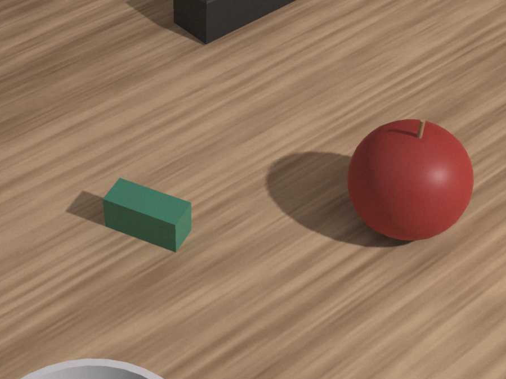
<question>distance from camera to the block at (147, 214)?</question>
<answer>approx. 18 inches</answer>
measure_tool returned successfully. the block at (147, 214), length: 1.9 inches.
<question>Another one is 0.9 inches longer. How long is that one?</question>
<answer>2.8 inches</answer>
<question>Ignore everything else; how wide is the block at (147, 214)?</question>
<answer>approx. 1 inch</answer>
